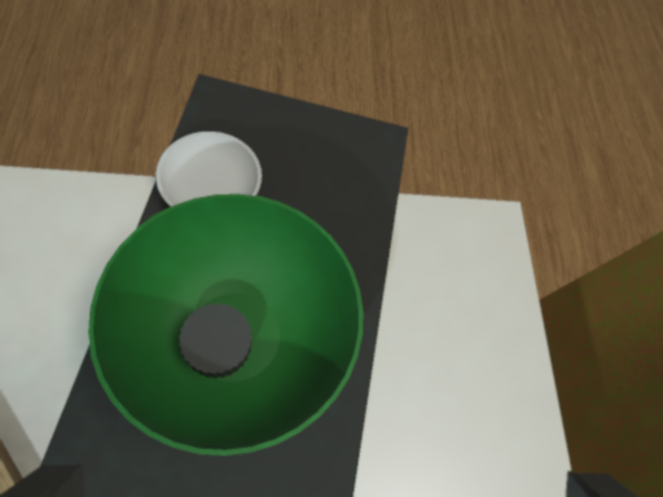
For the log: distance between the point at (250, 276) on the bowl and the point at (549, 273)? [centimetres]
116.3 cm

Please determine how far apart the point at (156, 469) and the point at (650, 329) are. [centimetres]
59.4 cm

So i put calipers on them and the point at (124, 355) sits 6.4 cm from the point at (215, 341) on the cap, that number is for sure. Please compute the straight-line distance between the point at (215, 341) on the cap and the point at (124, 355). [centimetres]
6.4 cm

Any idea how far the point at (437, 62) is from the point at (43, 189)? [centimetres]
145 cm

